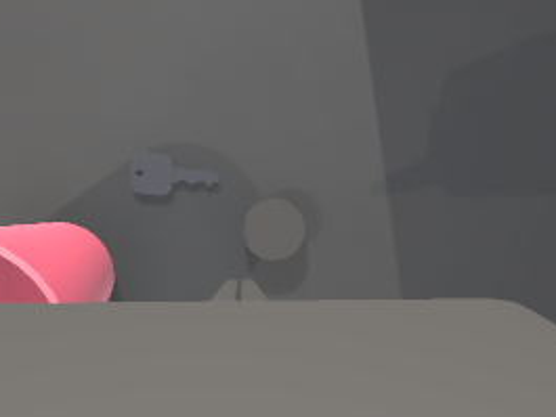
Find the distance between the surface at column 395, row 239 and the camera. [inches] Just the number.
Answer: 10
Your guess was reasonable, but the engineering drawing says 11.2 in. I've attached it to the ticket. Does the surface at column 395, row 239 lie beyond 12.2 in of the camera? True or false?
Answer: False.
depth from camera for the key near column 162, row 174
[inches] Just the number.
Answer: 10.4
